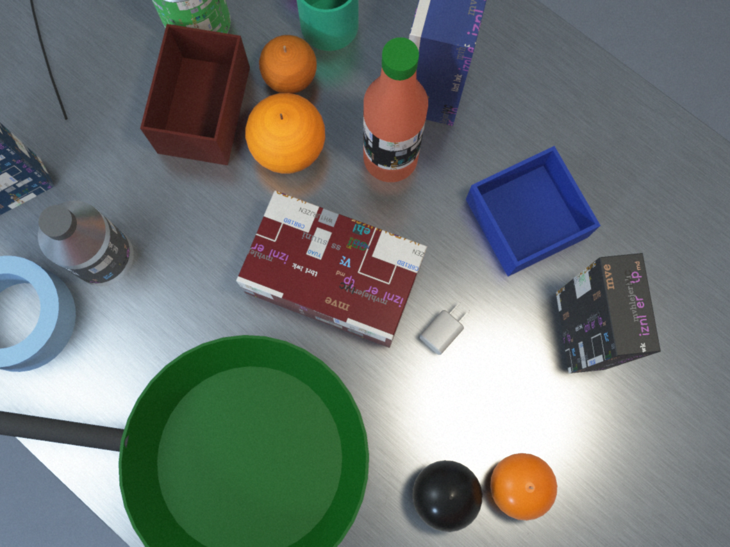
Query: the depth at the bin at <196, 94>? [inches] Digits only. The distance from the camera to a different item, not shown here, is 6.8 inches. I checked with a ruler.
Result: 34.8
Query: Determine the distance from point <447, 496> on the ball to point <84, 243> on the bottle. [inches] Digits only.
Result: 16.1
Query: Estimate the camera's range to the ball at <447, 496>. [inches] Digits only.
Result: 28.7
